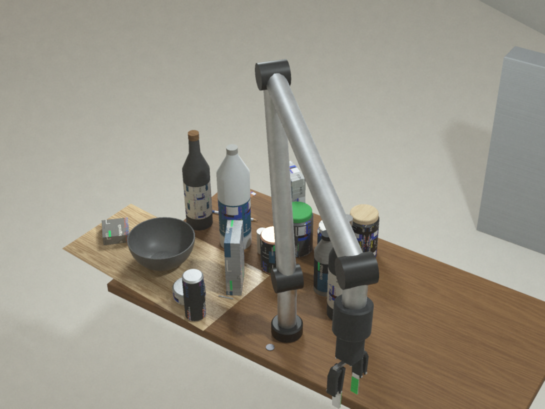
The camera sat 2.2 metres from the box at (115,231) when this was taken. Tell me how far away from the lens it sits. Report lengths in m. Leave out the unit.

2.2

